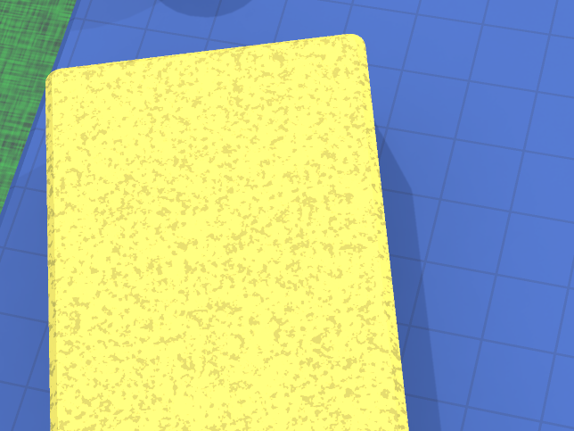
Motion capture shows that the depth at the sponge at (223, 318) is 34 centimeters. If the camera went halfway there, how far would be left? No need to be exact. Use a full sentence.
Going by the figure you gave, it's 17 centimeters.
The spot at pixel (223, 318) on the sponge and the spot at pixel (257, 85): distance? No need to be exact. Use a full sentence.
The 3D distance between the spot at pixel (223, 318) on the sponge and the spot at pixel (257, 85) comes to 5 centimeters.
